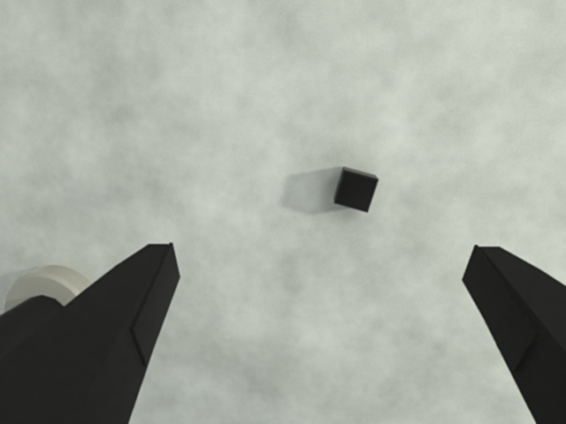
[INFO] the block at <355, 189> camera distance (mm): 256
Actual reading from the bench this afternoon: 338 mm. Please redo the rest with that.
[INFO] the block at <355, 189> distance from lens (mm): 338
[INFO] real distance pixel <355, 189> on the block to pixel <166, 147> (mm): 207
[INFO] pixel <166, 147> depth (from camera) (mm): 388
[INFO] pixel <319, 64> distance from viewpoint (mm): 348
